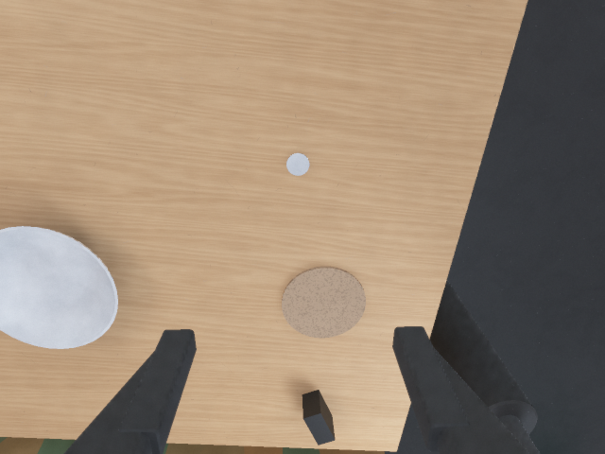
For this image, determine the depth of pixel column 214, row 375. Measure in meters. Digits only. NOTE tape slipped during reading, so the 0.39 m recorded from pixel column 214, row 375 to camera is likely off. 0.524
